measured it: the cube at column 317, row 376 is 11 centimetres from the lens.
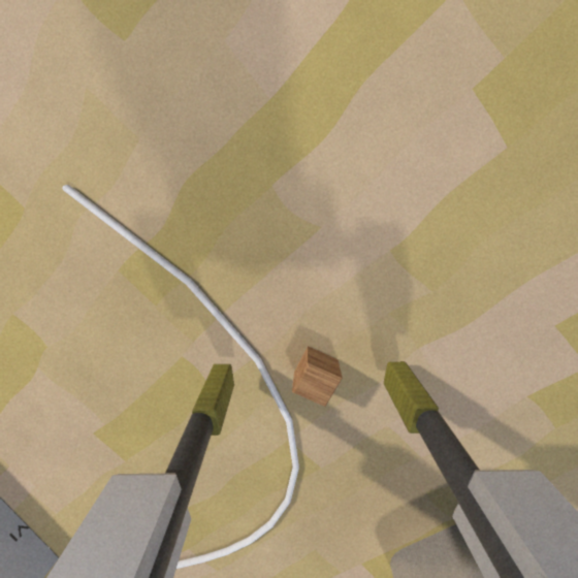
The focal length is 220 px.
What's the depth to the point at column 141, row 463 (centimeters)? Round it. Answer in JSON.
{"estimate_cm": 16}
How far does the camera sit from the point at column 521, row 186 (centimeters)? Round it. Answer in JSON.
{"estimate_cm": 10}
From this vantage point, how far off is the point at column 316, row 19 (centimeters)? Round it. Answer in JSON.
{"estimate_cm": 9}
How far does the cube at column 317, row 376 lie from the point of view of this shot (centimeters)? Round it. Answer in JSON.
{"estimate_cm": 11}
